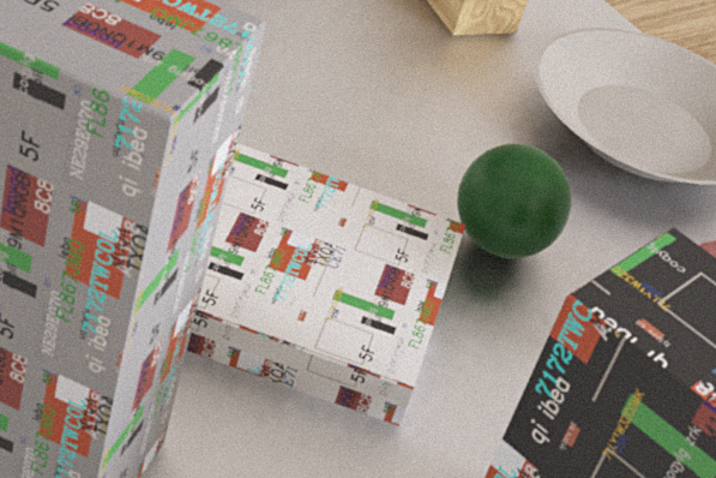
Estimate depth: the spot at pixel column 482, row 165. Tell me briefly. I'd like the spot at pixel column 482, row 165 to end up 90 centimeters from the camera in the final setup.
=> Depth: 72.5 centimeters.
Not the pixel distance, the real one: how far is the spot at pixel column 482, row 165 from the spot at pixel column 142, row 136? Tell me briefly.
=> About 31.6 centimeters apart.
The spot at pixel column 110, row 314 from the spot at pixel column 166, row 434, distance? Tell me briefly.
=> I get 13.5 centimeters.
